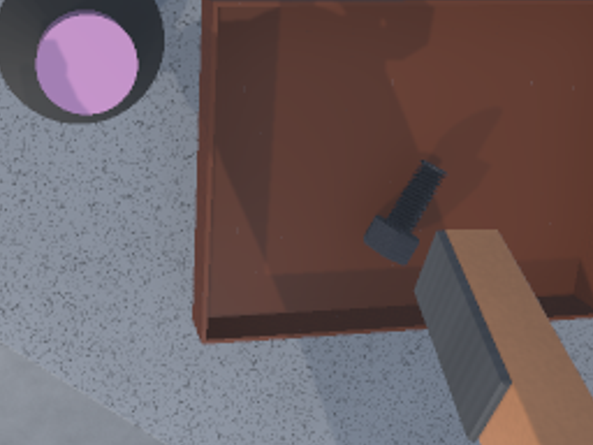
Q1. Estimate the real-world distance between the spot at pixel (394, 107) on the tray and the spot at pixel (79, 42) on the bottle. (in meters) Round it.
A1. 0.24 m

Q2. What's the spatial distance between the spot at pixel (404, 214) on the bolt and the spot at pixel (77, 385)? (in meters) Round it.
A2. 0.21 m

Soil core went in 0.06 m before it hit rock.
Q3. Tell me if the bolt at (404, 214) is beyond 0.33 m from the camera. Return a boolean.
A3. True

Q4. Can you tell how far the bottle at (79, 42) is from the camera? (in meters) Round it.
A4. 0.18 m

